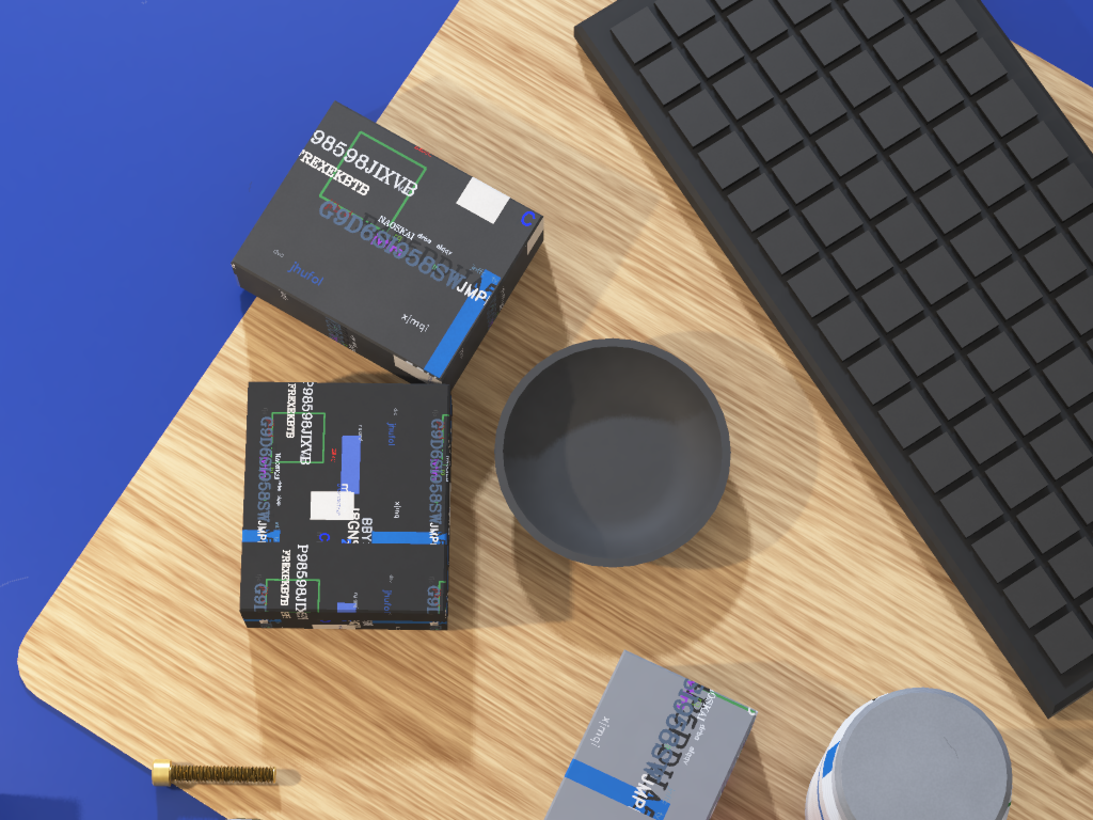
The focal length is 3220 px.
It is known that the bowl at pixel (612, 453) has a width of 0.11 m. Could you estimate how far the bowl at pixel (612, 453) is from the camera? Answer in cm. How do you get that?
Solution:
True size = 11.0 cm (from the question)
Edge pixels: (530, 370), (694, 534)
Apparent size = √((694 - 530)² + (534 - 370)²) = 232 px
Depth = focal length · true size / apparent size = 3220 · 11.0 / 232 = 152.7 cm
